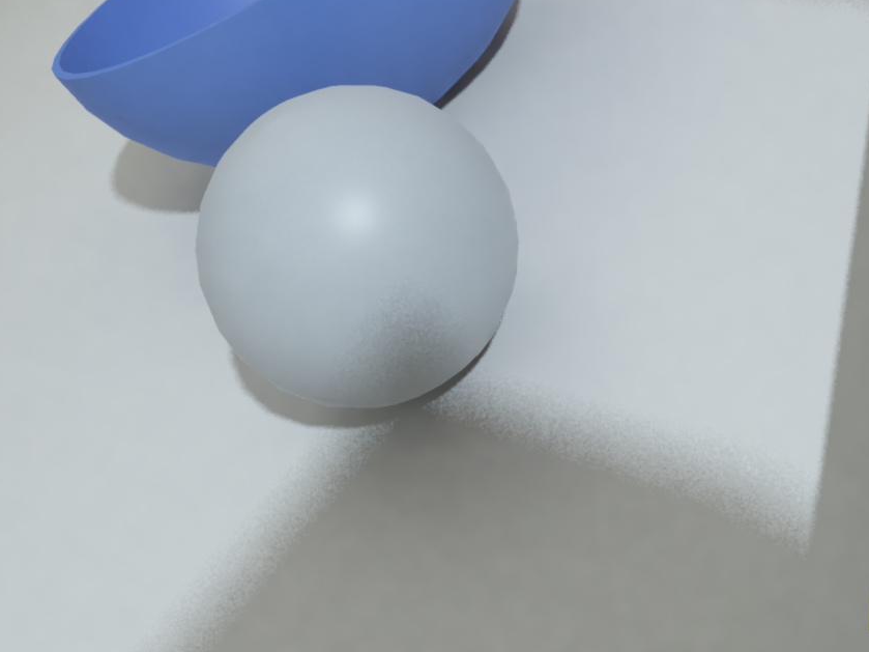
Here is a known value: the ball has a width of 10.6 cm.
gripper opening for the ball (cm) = 10.6
